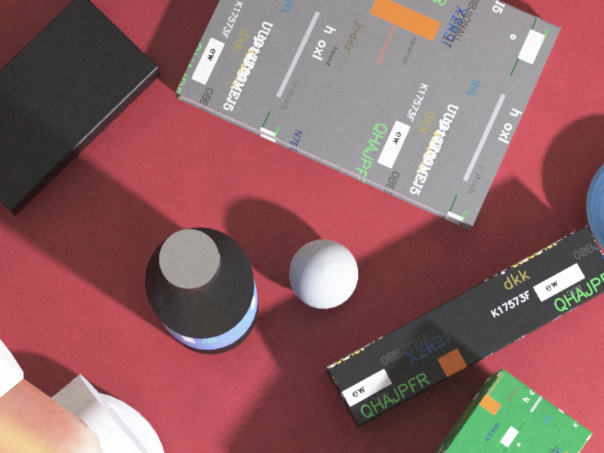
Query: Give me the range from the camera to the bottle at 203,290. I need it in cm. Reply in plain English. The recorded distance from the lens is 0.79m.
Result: It's 79 centimetres, as stated.
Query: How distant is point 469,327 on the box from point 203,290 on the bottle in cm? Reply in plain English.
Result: I get 20.3 centimetres.
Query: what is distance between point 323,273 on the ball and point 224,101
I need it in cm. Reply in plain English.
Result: It comes to 11.6 centimetres.
